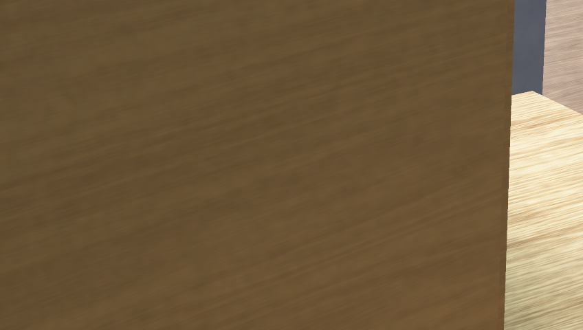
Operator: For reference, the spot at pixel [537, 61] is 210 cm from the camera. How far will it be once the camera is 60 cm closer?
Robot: 150 cm.
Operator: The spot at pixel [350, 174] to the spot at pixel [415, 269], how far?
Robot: 6.2 cm.
